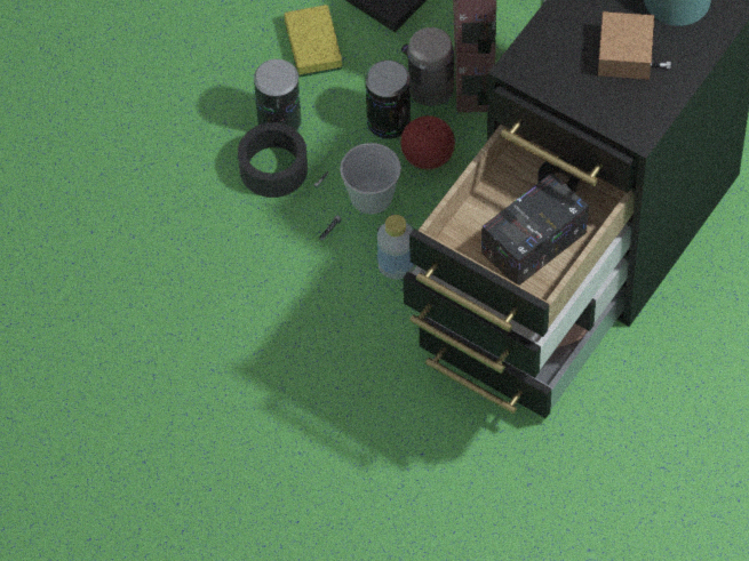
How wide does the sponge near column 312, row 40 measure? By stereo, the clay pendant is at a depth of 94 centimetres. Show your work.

Depth ≈ 480.1 cm
Edge pixels: (290, 46), (334, 35)
Size in the image = sqrt((334 - 290)^2 + (46 - 35)^2) = 45 px
Focal length ≈ 3160 px
True size = depth * size in the image / focal length = 480.1 * 45 / 3160 = 6.8 cm
